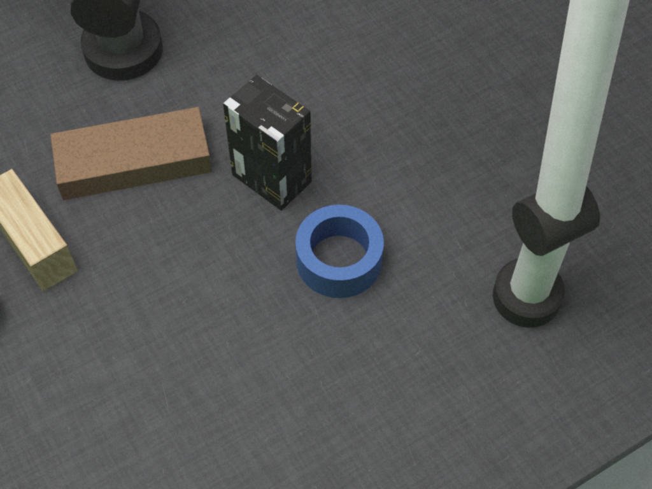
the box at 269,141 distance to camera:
1.29 m.
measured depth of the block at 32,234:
1.31 m.
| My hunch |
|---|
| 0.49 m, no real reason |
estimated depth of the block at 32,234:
1.31 m.
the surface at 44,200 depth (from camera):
1.42 m.
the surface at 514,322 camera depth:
1.32 m.
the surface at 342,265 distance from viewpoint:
1.37 m.
